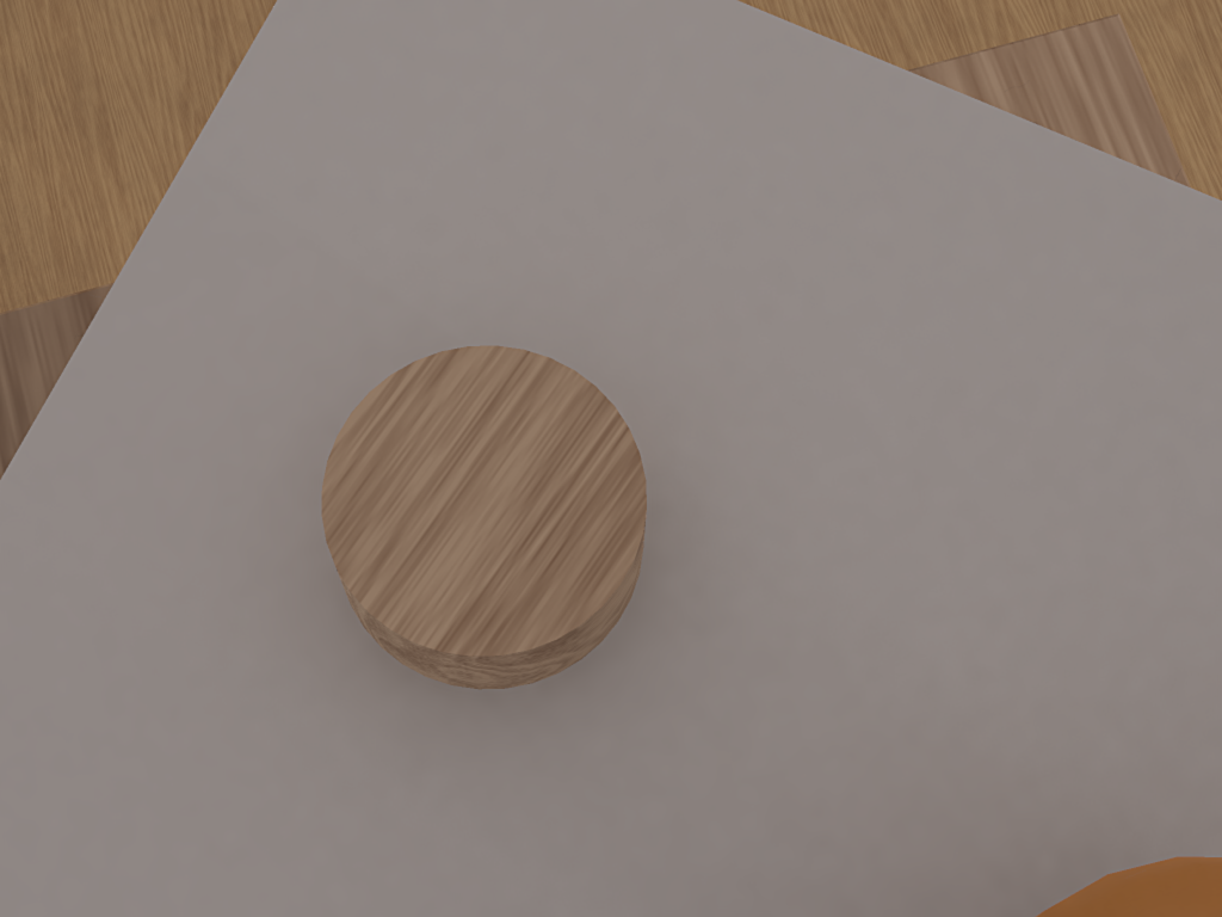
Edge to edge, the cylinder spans 4.7 centimeters.
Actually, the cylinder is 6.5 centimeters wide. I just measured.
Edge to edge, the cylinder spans 6.5 centimeters.
